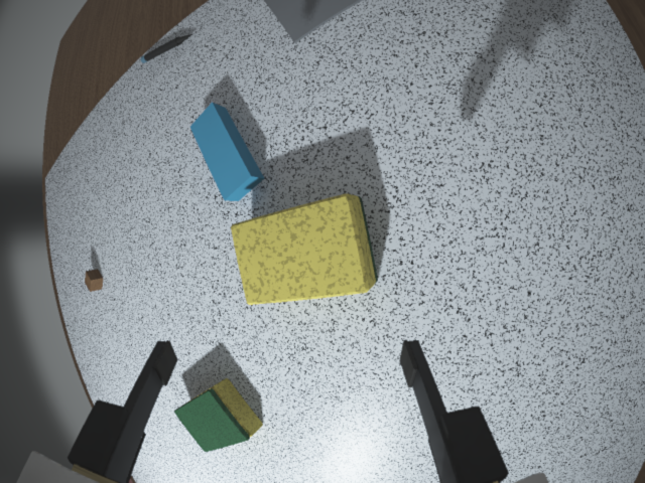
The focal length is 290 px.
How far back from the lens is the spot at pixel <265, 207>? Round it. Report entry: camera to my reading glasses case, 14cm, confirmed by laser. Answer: ~24cm.
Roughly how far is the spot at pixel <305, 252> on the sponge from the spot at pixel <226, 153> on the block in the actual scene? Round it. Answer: ~11cm.
